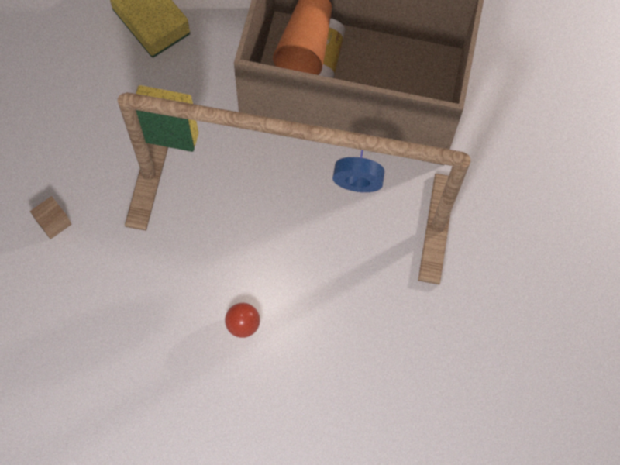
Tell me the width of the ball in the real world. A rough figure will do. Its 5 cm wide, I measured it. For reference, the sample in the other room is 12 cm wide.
5 cm
